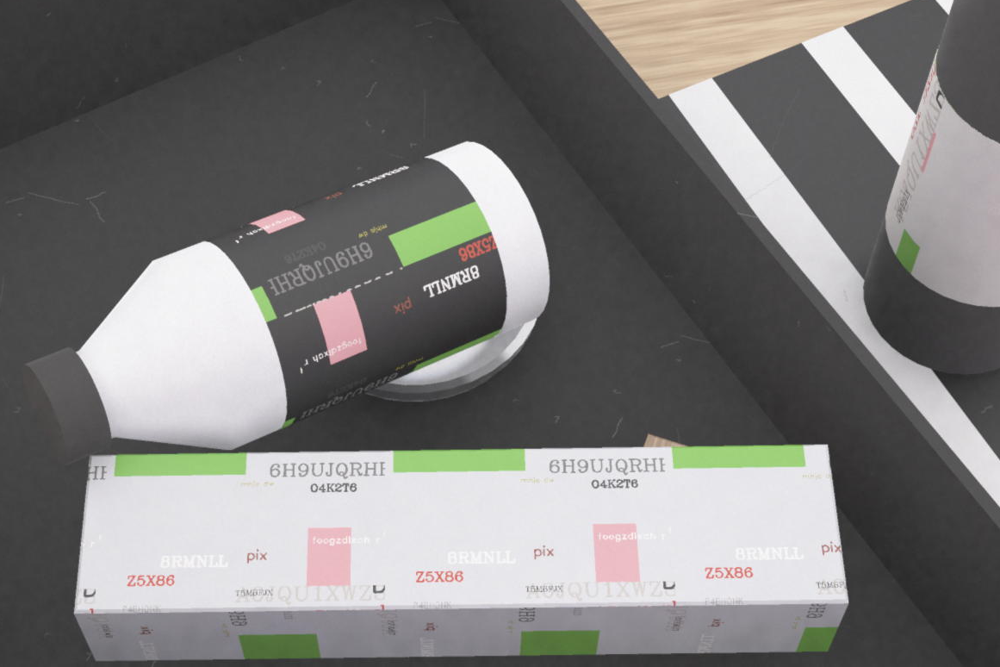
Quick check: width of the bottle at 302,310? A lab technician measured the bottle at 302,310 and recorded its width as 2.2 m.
It looks closer to 2.2 inches, so I'd double-check that 2.2 m.
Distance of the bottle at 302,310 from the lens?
20.3 inches.
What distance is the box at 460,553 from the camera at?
19.7 inches.
